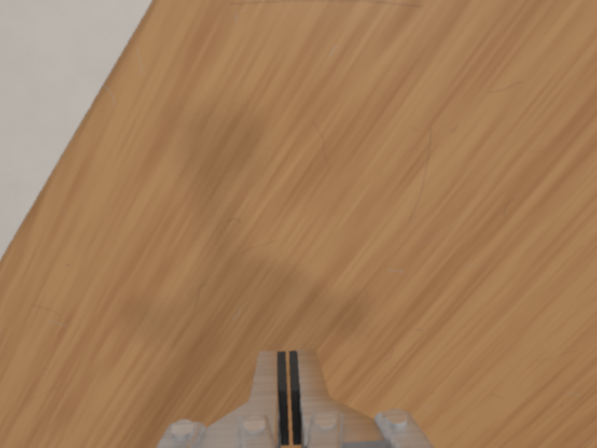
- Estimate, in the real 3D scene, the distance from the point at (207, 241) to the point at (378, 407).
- My estimate is 0.145 m.
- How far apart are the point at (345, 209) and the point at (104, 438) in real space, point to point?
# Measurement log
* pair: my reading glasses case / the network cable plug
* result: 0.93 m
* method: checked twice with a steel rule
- Close to 0.208 m.
